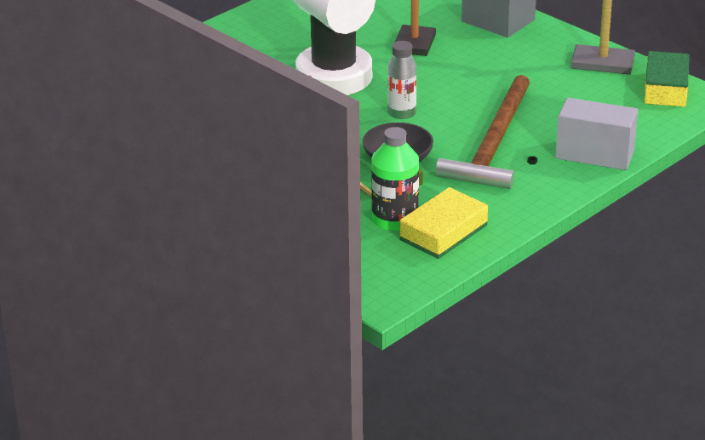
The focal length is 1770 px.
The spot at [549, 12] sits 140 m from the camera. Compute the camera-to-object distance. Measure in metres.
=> Roughly 4.76 m. The 140 m figure must have the wrong number or unit.
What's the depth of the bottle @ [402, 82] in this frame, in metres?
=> Around 2.66 m.
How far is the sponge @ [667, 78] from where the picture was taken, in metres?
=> Around 2.7 m.
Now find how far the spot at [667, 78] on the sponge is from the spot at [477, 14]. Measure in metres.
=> Around 0.37 m.
